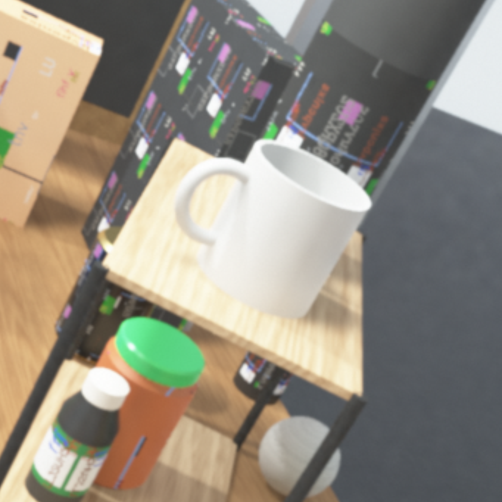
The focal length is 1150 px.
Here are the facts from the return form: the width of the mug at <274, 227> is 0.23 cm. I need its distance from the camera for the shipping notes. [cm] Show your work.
0.23 cm can't be right, so I'll go by the picture.
True size ≈ 10.6 cm
Endpoints: (187, 175), (334, 262)
Apparent size = √((334 - 187)² + (262 - 175)²) = 171 px
Depth = focal length · true size / apparent size = 1150 · 10.6 / 171 = 71.3 cm
